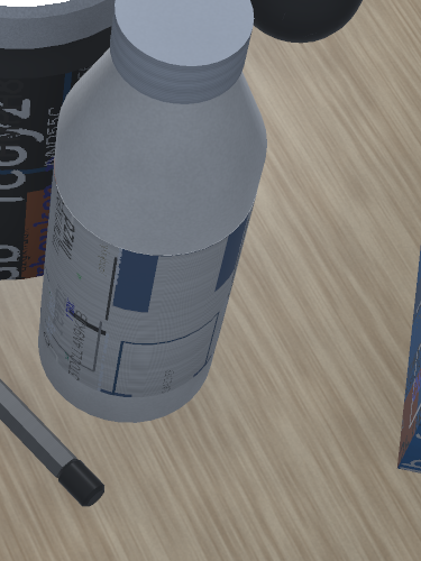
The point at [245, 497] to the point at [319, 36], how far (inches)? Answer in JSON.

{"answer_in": 6}

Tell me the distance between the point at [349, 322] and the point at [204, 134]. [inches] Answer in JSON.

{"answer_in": 5}

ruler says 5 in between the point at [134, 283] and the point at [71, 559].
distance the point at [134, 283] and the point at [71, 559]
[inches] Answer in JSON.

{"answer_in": 5}

